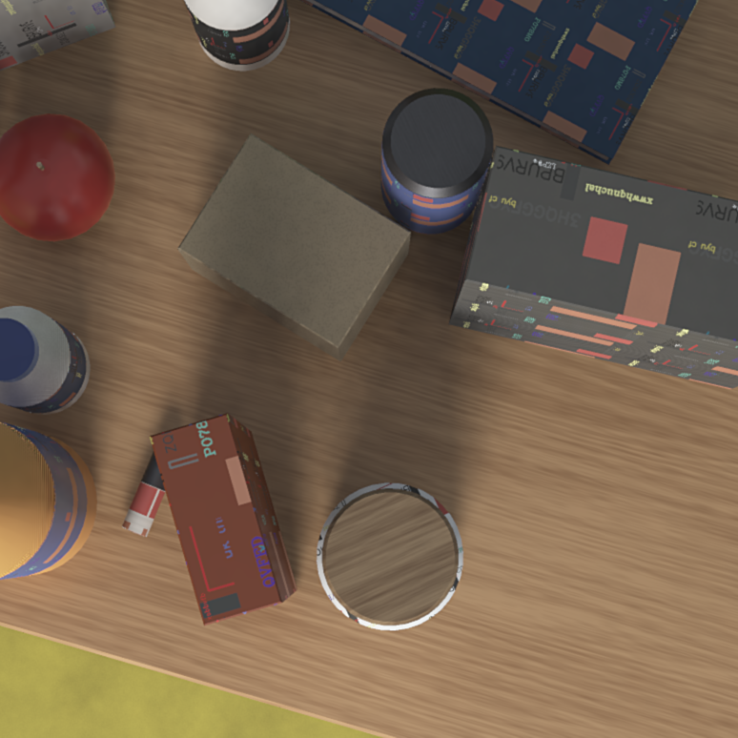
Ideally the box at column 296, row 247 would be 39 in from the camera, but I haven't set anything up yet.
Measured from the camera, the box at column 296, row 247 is 41 in away.
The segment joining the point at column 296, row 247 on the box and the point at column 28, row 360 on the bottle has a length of 6 in.
